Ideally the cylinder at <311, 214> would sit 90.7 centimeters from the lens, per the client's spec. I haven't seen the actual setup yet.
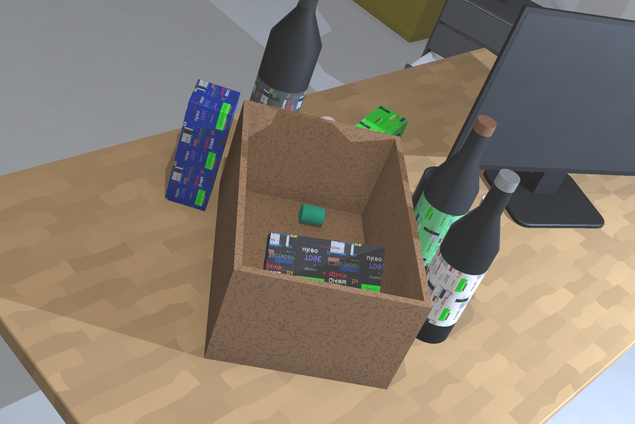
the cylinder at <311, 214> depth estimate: 137.7 centimeters
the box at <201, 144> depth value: 126.8 centimeters
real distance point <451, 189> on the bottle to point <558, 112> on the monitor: 37.8 centimeters
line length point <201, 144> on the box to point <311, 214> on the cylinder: 22.5 centimeters
